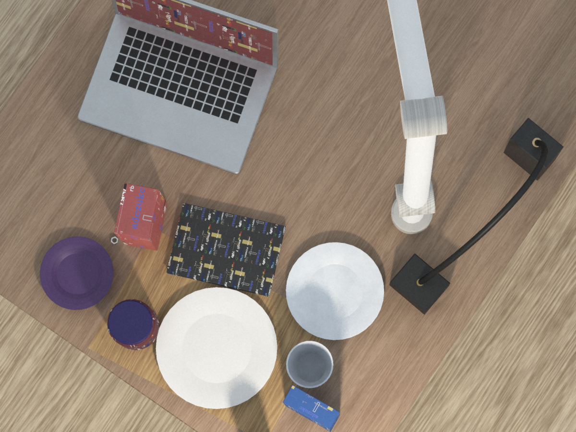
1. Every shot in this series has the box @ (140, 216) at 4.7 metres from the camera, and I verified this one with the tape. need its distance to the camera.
4.7 metres.
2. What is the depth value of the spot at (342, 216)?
4.93 metres.
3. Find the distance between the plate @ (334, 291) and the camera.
4.89 metres.
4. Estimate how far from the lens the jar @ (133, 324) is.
4.76 metres.
